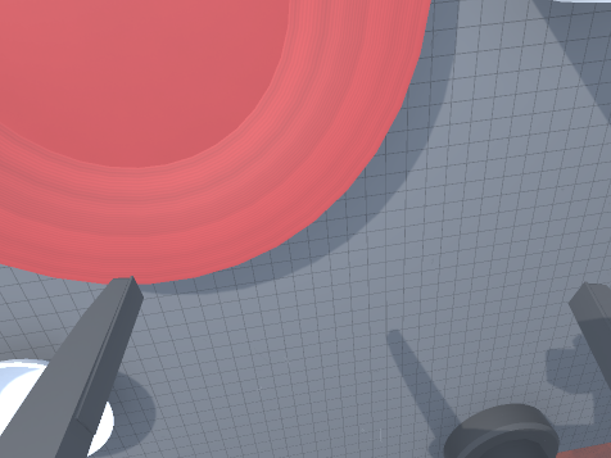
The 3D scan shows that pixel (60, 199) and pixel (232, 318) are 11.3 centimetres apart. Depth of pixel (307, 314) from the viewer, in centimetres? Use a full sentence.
The z-distance from the camera to pixel (307, 314) is 26 centimetres.

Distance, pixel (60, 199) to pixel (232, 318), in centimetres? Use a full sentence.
As the crow flies, pixel (60, 199) to pixel (232, 318) is 11.3 centimetres.

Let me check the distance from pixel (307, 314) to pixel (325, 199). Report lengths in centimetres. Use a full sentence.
Taking depth into account, pixel (307, 314) and pixel (325, 199) are 9.1 centimetres apart.

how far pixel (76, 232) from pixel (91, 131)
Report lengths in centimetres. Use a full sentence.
The Euclidean distance from pixel (76, 232) to pixel (91, 131) measures 4.8 centimetres.

